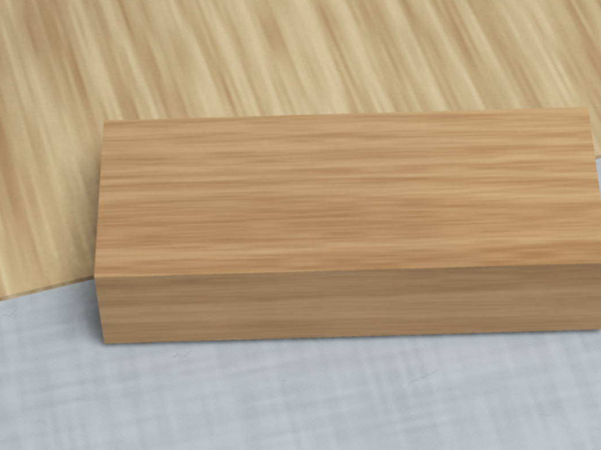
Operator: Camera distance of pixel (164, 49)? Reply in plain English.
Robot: Maybe 57.1 centimetres.
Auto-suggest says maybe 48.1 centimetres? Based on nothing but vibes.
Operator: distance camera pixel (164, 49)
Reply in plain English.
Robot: 57.1 centimetres.
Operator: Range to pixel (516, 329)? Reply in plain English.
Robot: I'd estimate 50.7 centimetres.
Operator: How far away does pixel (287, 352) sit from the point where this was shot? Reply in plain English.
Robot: The camera is 50.7 centimetres from pixel (287, 352).
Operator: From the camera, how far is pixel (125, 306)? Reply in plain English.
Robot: It's 49.8 centimetres away.
